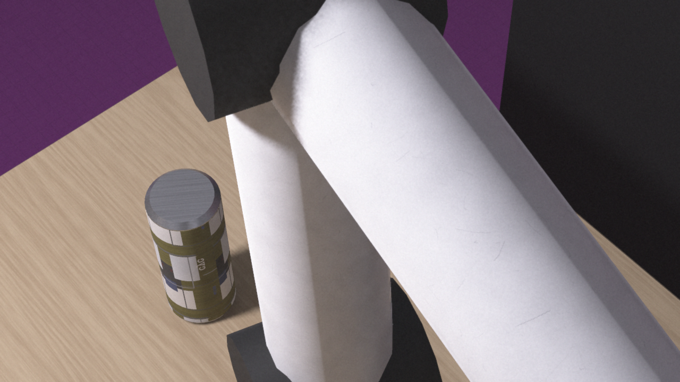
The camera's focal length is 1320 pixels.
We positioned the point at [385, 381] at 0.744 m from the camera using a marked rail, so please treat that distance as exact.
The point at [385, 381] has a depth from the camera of 0.744 m.
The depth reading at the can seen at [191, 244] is 0.916 m.
